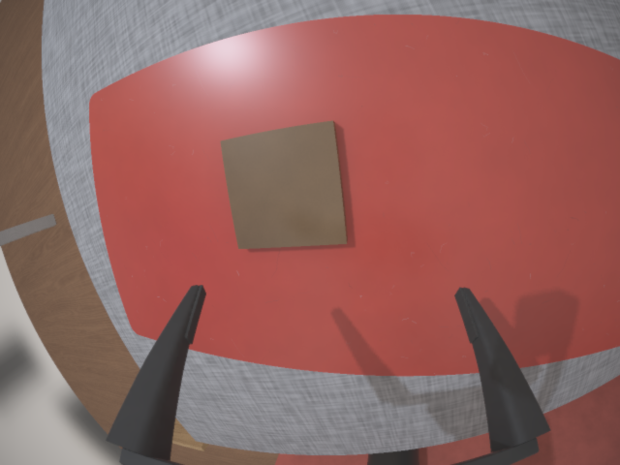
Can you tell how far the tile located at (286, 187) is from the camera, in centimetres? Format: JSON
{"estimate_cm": 15.8}
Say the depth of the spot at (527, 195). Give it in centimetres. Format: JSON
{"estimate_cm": 13.3}
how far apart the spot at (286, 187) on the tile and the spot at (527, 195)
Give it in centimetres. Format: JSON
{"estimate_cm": 14.7}
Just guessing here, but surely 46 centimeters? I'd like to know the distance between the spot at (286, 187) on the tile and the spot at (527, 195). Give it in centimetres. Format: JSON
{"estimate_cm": 14.7}
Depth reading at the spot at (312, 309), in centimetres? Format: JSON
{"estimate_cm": 18.6}
